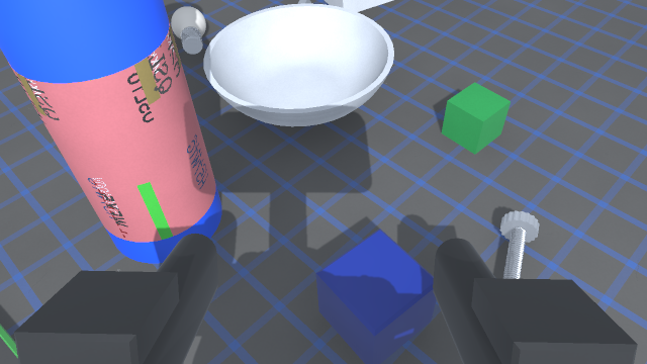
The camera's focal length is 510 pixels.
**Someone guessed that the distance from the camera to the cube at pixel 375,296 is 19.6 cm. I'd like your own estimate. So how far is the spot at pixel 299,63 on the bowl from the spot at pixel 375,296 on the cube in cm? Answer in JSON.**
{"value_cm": 17}

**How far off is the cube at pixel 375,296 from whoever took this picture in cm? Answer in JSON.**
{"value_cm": 16.3}

